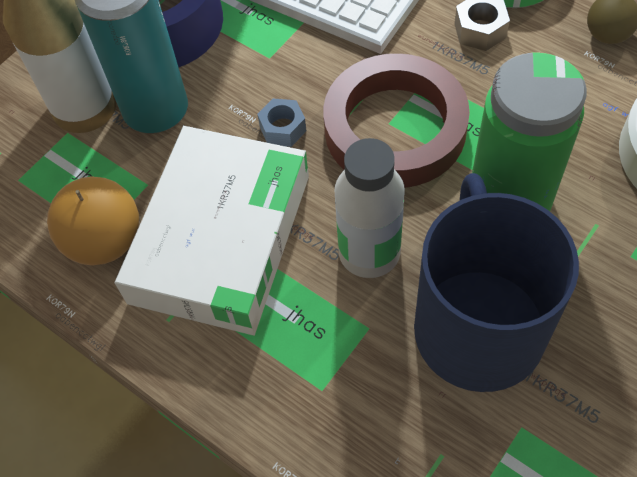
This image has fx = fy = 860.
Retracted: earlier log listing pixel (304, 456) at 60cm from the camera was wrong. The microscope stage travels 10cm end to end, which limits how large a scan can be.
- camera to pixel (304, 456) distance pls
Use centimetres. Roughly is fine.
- 55cm.
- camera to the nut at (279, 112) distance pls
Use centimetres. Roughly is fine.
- 67cm.
